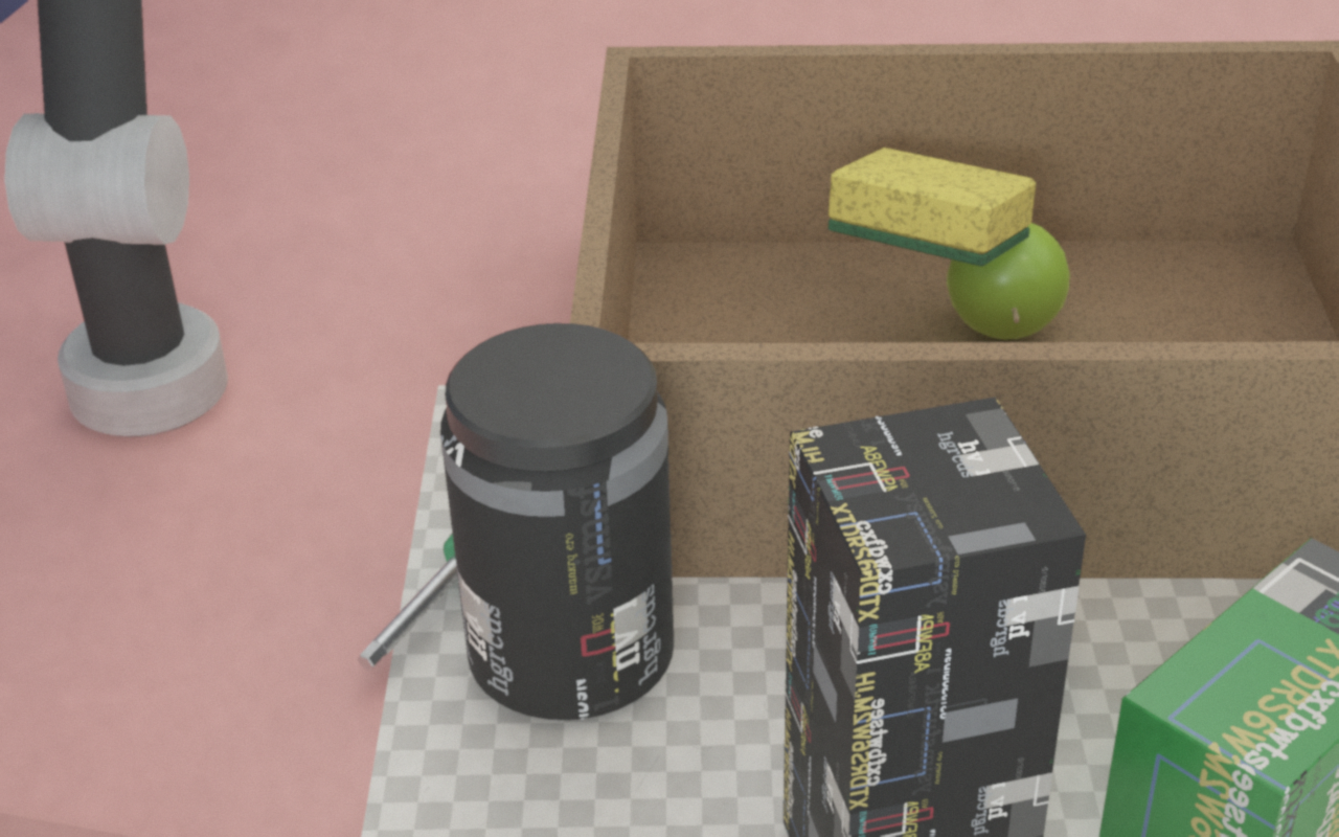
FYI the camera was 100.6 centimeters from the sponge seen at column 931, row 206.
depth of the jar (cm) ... 77.9
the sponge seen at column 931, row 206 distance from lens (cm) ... 100.6
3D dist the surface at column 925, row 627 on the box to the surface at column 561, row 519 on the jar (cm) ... 19.6
